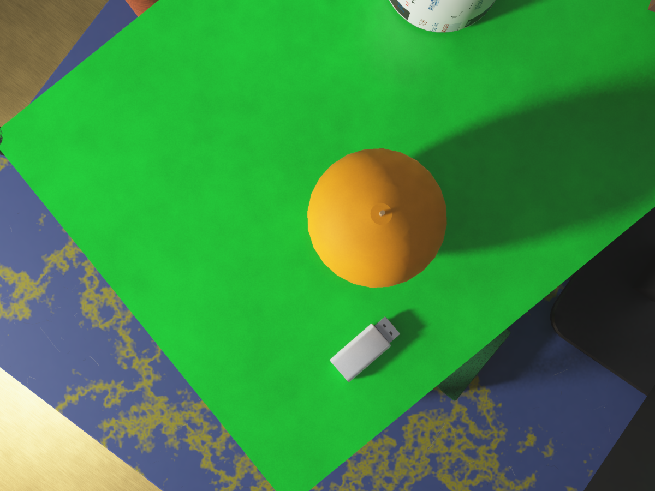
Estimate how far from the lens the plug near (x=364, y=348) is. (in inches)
18in
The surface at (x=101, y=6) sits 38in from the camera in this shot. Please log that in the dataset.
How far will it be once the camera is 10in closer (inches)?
28in
